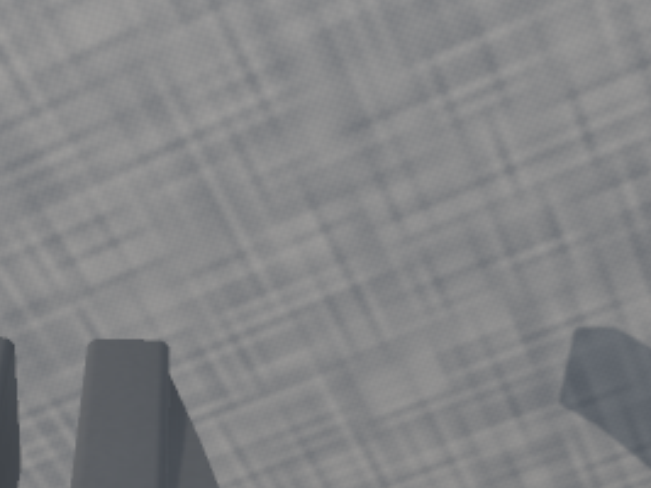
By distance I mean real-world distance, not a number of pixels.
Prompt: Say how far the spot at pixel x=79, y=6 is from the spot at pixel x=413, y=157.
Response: 5.6 cm

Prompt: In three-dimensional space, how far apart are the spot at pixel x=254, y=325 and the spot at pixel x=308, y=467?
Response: 3.2 cm

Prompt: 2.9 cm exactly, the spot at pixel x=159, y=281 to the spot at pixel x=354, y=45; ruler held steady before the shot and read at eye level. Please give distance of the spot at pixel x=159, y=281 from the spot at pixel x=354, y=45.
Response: 2.9 cm

